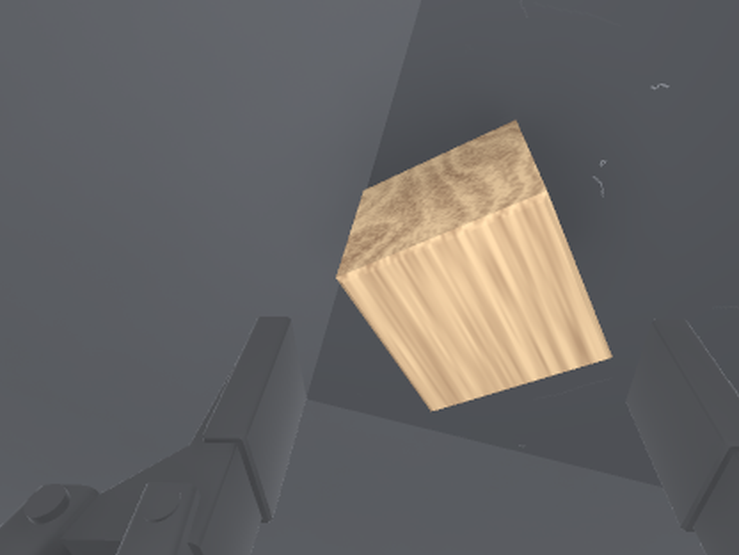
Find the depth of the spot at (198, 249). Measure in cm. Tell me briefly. The camera is 19.3cm from the spot at (198, 249).
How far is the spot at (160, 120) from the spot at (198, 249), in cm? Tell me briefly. About 5cm, straight-line.
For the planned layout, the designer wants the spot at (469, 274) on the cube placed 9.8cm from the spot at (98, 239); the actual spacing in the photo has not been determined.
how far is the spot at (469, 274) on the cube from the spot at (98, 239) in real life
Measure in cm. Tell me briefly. That's roughly 15.2cm.
